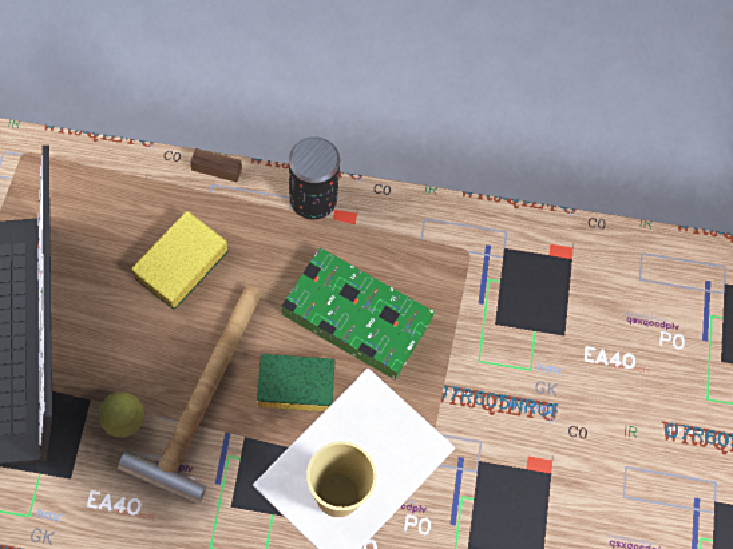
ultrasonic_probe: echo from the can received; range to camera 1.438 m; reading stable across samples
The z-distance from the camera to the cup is 1.151 m.
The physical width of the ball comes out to 0.054 m.
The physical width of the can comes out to 0.062 m.
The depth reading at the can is 1.438 m.
